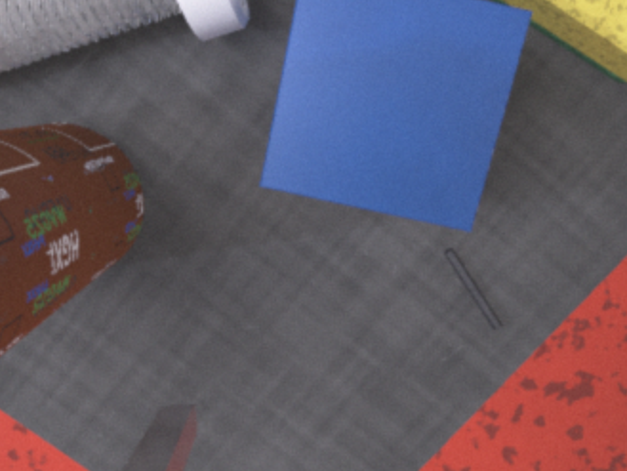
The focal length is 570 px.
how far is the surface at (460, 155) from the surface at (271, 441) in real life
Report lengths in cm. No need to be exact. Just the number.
14

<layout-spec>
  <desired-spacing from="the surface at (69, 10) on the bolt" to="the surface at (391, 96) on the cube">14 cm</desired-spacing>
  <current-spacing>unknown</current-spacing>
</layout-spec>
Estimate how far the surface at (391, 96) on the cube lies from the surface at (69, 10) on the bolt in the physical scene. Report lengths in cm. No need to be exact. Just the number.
10

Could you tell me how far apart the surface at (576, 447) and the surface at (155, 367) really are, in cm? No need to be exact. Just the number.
16

